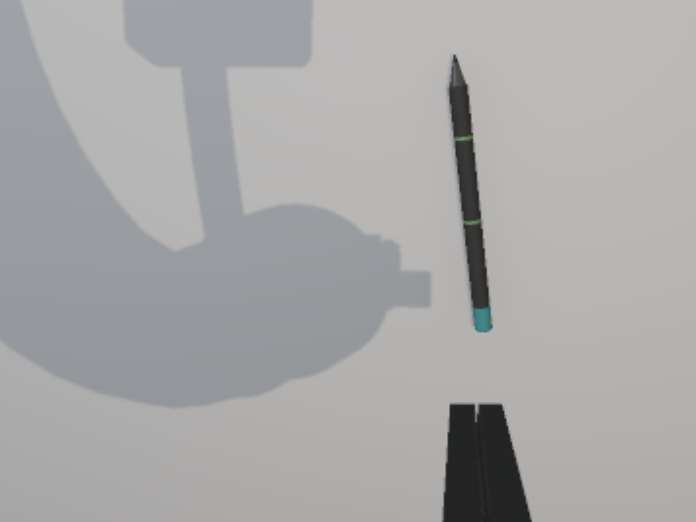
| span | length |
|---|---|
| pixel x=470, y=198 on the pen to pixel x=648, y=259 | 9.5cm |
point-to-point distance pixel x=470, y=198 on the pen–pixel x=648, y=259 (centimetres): 9.5
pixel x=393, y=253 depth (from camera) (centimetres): 31.1
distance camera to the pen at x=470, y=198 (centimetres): 28.3
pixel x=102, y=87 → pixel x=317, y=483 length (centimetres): 24.6
